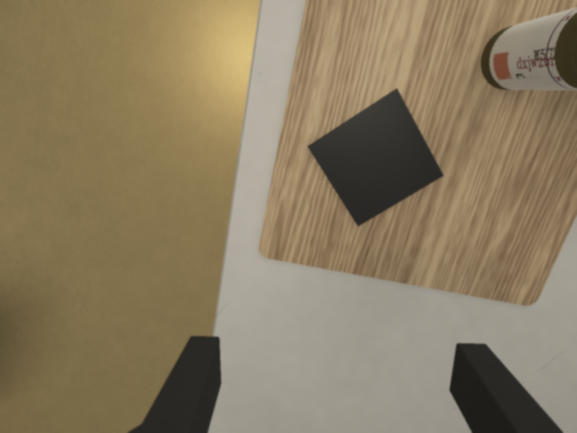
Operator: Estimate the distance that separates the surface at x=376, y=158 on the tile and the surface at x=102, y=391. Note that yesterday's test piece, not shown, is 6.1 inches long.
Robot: 53.9 inches
